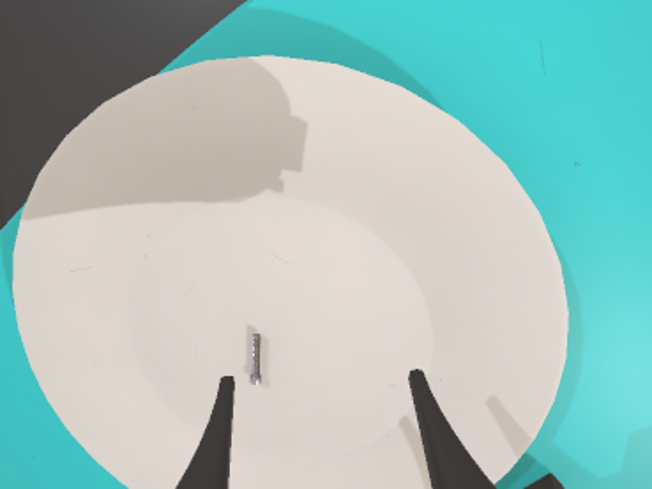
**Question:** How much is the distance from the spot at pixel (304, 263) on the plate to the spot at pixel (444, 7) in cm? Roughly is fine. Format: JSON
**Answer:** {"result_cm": 10}

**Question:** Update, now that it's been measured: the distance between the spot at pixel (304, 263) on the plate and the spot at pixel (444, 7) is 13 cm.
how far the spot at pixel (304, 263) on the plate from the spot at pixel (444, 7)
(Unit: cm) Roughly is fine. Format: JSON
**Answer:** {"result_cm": 13}

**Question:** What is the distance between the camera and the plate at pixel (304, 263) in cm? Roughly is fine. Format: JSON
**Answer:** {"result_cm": 22}

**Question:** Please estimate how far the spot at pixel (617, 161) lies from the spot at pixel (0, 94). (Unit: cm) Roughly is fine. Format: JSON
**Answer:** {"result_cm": 196}

